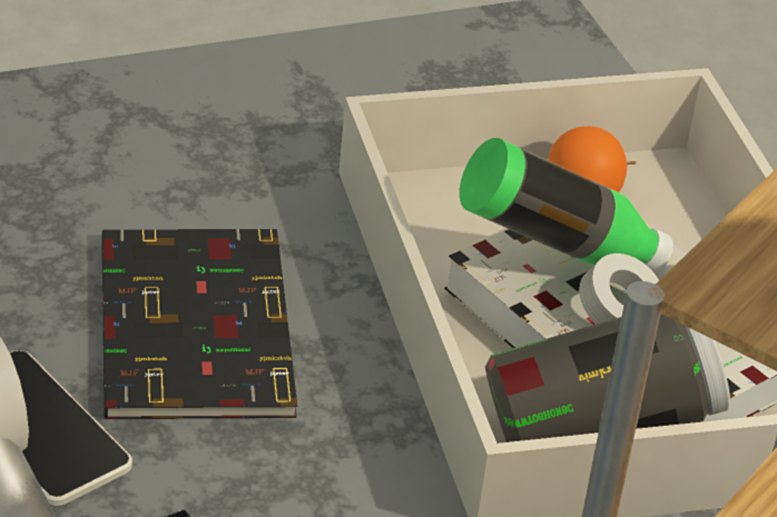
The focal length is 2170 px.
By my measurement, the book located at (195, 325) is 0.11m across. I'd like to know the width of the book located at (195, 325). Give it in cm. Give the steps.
Physical size ≈ 11.0 cm (from the question)
There's nothing to calculate: the width is 11.0 cm.
